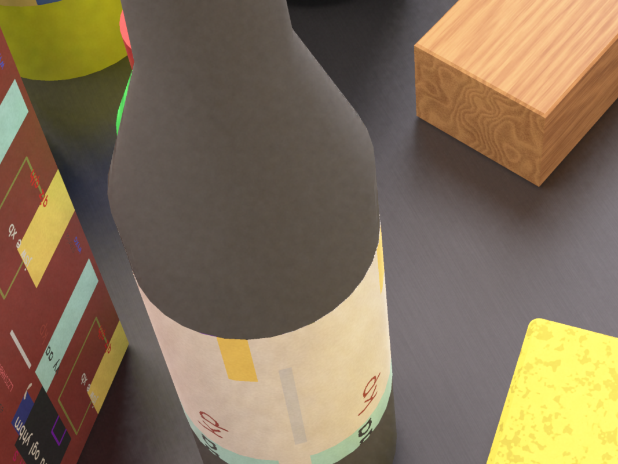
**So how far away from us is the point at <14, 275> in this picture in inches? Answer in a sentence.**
That's 13.6 inches.

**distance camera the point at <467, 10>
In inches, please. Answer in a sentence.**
It's roughly 17.8 inches from the lens.

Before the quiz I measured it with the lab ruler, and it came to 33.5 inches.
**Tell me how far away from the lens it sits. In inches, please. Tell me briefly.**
33.5 inches, as you mentioned.

